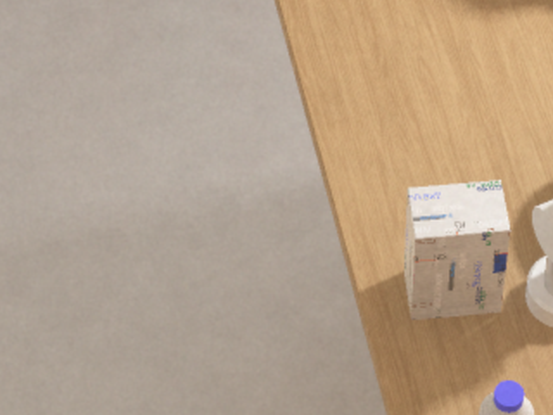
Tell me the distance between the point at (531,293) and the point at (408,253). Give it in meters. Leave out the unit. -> 0.15
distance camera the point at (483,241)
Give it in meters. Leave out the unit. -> 2.05
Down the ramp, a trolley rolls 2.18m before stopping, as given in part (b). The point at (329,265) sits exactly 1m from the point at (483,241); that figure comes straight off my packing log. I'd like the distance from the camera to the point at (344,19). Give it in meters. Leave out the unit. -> 2.39
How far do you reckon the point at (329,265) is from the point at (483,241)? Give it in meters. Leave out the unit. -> 1
